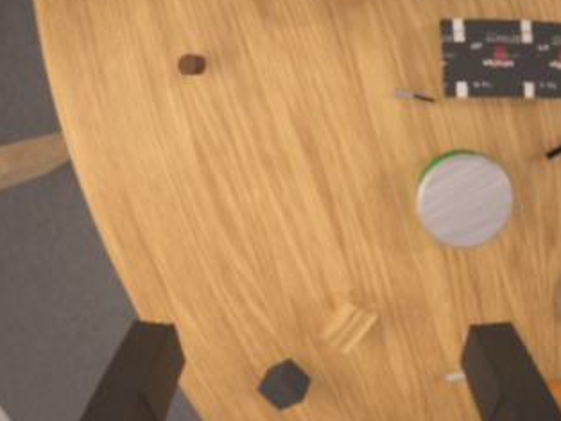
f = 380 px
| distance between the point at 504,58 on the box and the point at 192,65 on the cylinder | 281 millimetres |
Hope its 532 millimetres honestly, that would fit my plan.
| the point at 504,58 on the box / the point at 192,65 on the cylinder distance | 281 millimetres |
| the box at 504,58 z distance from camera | 258 millimetres |
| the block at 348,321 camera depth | 375 millimetres |
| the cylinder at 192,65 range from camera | 347 millimetres |
